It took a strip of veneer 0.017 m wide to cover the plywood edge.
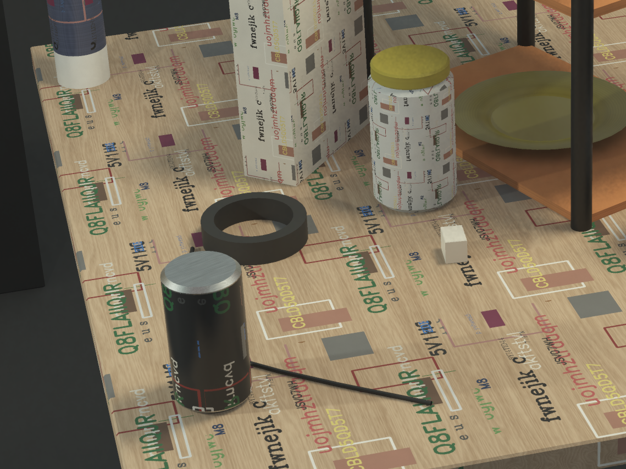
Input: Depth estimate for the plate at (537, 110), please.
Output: The plate at (537, 110) has a depth from the camera of 2.05 m.
